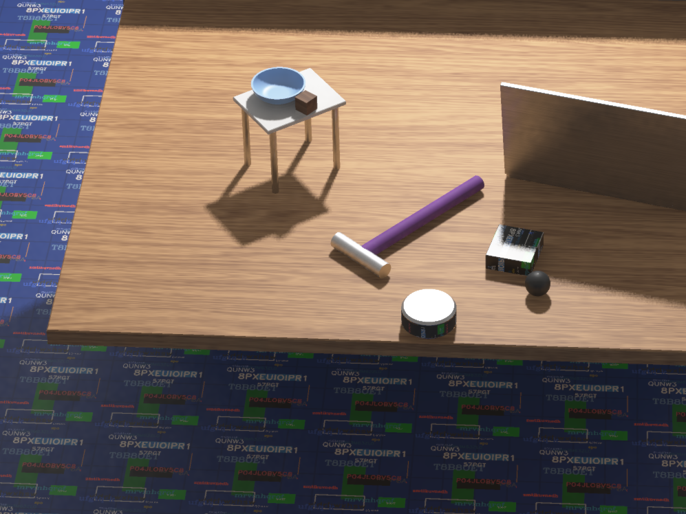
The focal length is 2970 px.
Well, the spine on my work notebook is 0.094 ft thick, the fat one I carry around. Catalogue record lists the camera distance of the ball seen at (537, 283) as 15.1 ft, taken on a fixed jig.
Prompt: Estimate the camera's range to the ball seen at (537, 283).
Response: 15.1 ft from the camera.

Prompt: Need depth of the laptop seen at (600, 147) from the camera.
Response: Depth: 15.5 ft.

